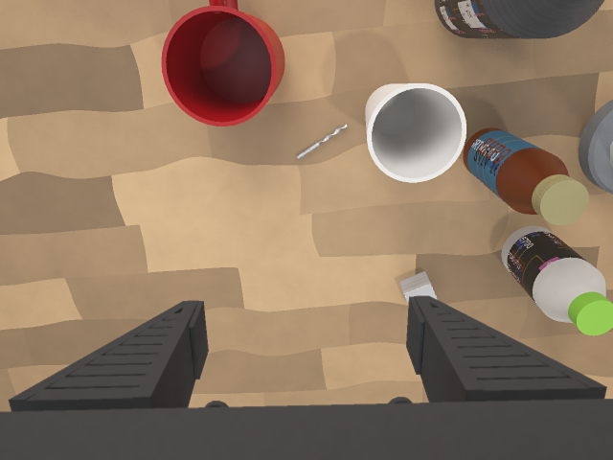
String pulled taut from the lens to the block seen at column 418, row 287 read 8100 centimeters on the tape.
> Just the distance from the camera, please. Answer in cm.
About 46.2 centimeters, going by the photo. Is 8100 centimeters a typo?
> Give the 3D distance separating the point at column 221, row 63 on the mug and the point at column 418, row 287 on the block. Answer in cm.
They're about 26.7 centimeters apart.
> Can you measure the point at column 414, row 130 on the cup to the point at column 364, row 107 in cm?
I'd say 4.9 centimeters.
